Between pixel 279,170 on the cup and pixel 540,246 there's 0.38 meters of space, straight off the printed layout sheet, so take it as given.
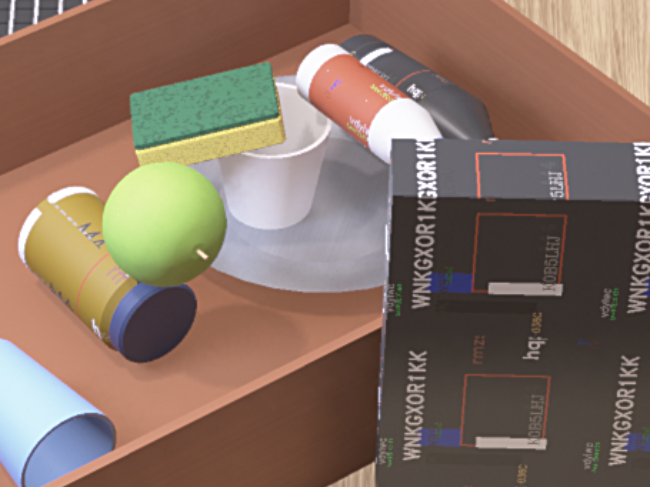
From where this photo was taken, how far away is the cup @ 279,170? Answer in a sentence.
It's 2.03 meters away.
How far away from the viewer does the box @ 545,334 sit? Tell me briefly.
Depth: 1.74 meters.
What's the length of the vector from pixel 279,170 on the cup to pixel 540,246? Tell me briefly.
0.38 meters, going by the figure you gave.
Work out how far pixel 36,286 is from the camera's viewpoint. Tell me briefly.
2.03 meters.
